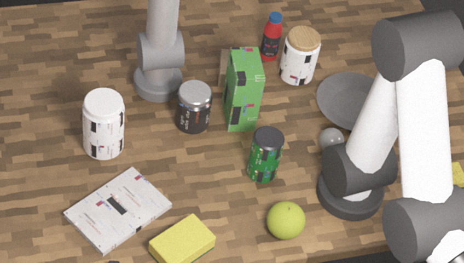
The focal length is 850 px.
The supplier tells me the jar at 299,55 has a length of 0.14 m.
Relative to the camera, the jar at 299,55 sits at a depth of 1.91 m.
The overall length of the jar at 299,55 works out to 0.14 m.
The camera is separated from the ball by 1.83 m.
